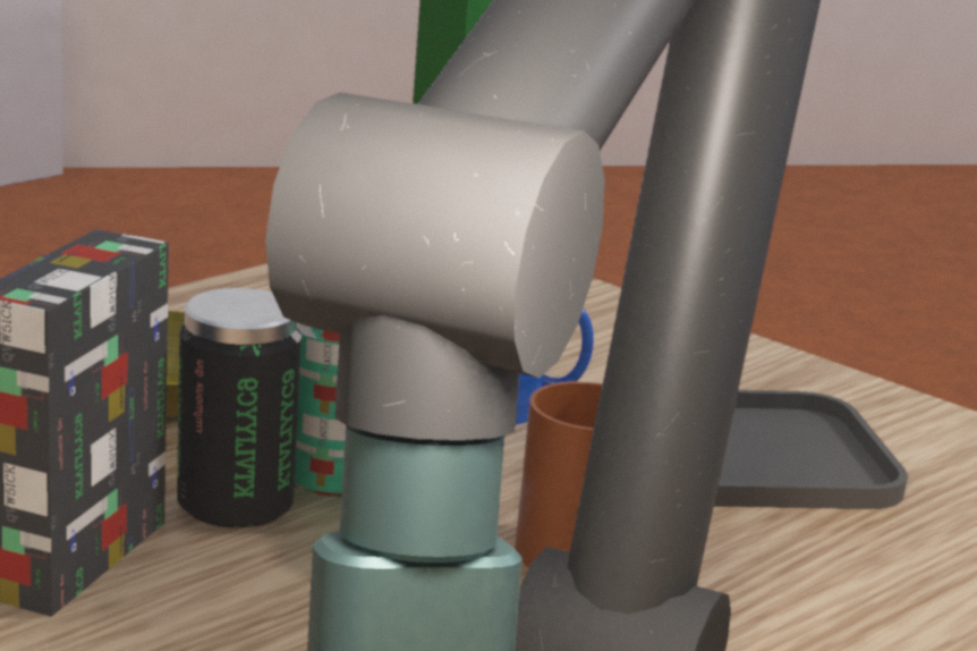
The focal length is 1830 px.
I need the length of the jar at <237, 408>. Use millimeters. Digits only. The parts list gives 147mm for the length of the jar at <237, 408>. 147
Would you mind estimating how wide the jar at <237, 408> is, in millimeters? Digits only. 72
